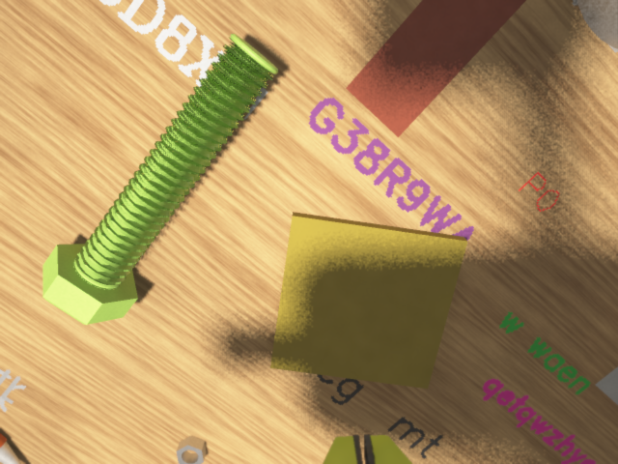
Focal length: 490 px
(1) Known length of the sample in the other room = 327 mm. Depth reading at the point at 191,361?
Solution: About 177 mm
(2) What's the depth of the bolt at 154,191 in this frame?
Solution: About 137 mm
